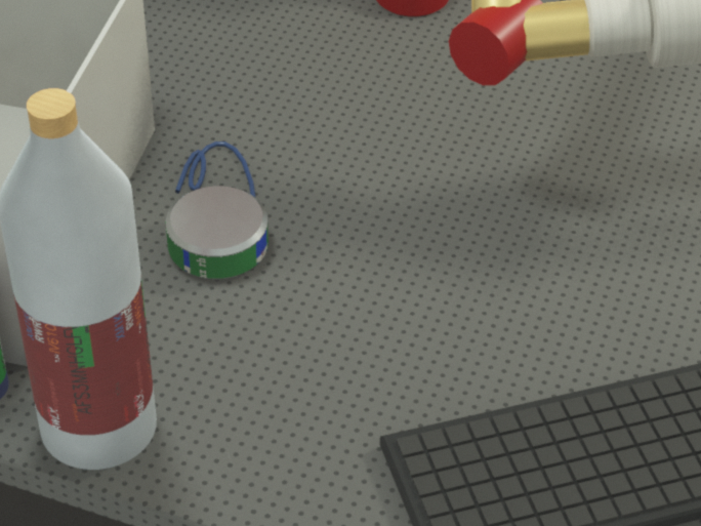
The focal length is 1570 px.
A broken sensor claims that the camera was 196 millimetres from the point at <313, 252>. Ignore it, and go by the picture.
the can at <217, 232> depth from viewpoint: 1297 millimetres
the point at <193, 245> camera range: 1286 millimetres
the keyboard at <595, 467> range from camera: 1156 millimetres
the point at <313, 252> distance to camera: 1332 millimetres
